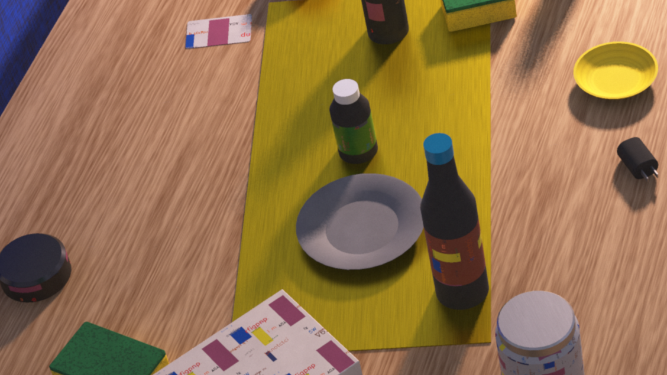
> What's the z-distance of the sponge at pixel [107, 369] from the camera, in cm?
approximately 219 centimetres
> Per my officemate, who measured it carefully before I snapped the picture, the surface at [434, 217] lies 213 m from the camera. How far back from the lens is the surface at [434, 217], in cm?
Roughly 213 centimetres. The 213 m figure must have the wrong number or unit.
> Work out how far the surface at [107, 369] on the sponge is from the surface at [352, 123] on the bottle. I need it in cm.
approximately 42 centimetres
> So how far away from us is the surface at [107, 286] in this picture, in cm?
approximately 233 centimetres
